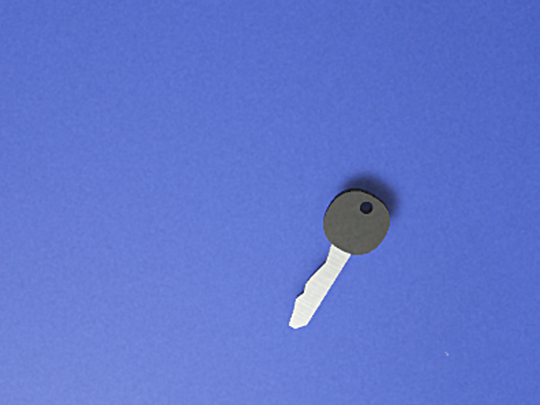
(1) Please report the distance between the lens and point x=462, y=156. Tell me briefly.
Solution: About 20.8 cm from the camera.
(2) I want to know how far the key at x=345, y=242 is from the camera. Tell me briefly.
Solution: That's 21.5 cm.
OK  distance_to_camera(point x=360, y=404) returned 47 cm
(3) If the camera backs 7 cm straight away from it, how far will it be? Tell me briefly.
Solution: That comes to 54 cm.
